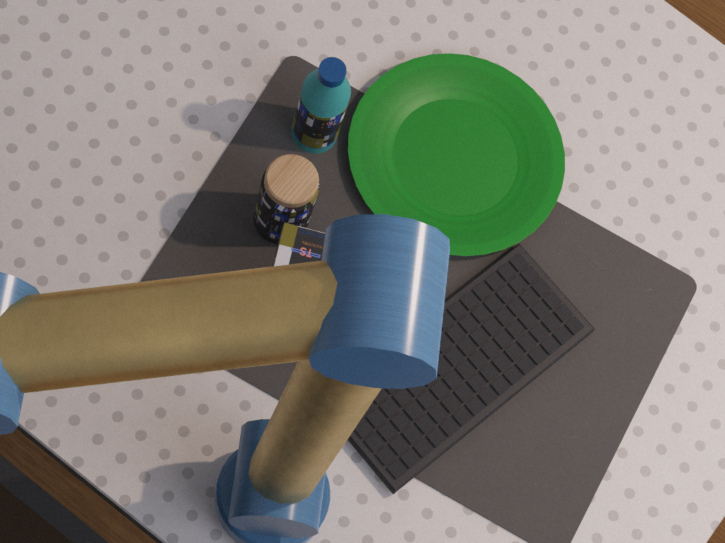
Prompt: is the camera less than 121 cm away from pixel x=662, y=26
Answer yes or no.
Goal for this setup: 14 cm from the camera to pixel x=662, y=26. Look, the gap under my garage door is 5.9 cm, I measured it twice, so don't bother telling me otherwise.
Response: No

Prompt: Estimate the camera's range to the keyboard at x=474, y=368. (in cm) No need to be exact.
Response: It's roughly 191 cm from the lens.

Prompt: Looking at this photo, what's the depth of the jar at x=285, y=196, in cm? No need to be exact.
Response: Depth: 183 cm.

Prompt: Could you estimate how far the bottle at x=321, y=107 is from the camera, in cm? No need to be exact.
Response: 188 cm or so.

